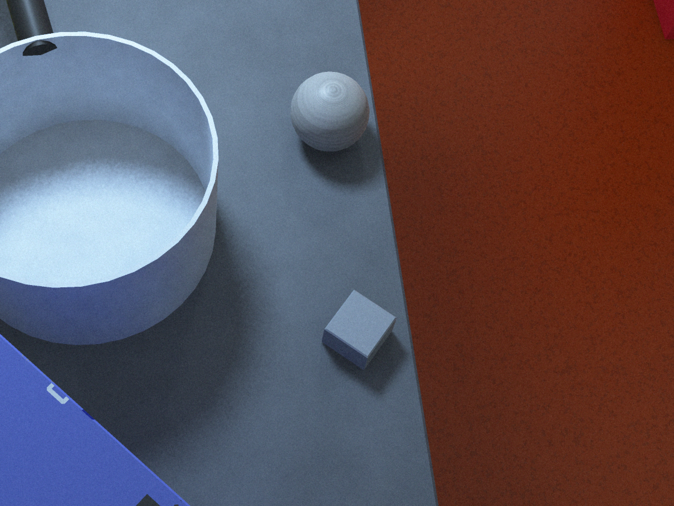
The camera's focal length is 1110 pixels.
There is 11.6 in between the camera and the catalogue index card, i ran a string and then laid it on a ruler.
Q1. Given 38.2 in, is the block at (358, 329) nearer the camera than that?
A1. Yes.

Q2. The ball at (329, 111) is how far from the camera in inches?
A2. 28.3 in.

